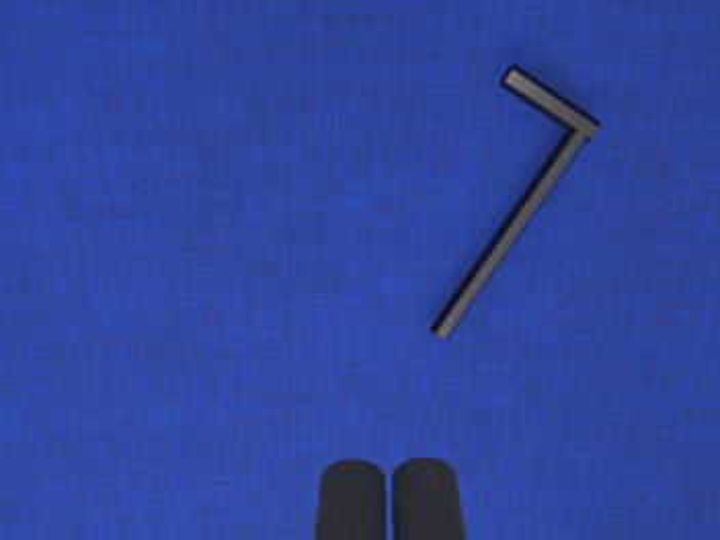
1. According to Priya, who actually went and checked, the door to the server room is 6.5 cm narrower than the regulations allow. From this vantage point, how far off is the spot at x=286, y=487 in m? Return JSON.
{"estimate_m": 0.218}
